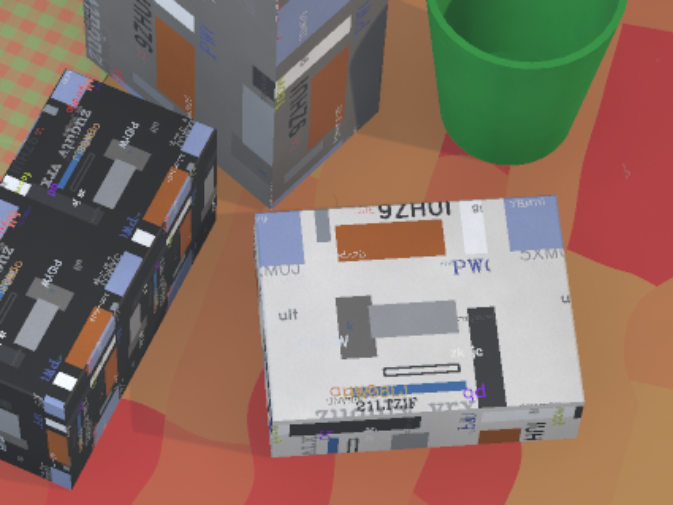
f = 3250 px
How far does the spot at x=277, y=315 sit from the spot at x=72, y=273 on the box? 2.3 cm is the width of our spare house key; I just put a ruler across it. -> 8.4 cm
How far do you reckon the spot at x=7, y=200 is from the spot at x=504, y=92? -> 18.9 cm
